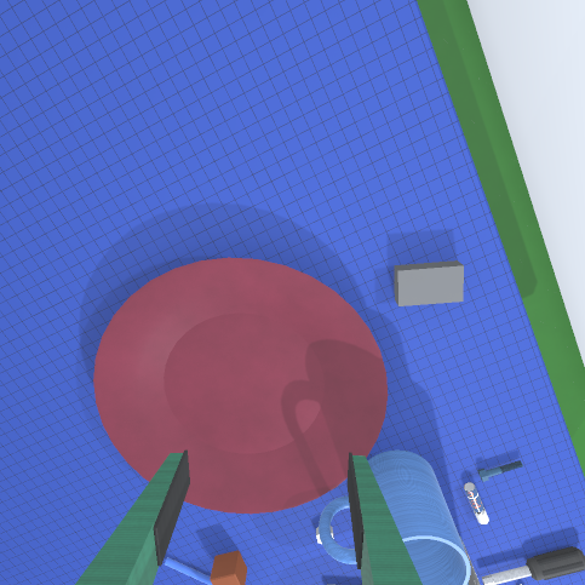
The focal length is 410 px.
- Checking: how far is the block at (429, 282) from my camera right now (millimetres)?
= 314
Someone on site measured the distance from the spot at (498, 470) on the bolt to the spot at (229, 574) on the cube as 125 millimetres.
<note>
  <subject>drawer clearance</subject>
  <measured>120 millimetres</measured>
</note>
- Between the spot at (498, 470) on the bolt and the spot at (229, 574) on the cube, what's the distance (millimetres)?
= 125
